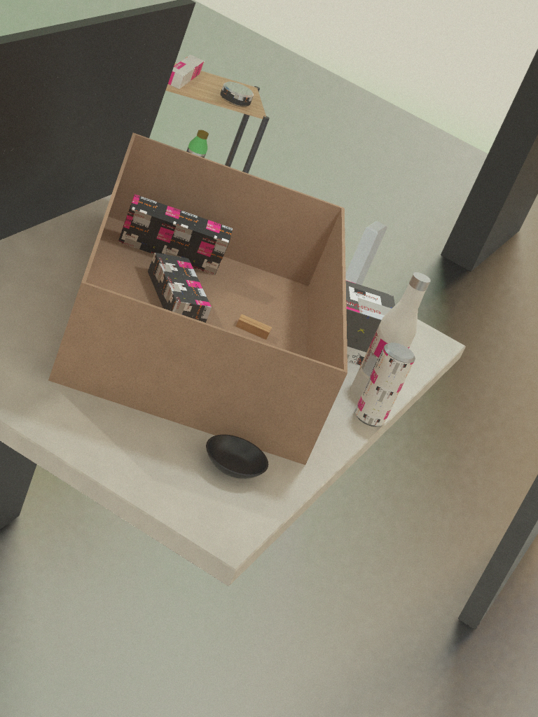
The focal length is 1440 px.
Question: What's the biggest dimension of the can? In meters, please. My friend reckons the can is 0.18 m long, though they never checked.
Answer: 0.14

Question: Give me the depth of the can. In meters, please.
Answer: 2.28

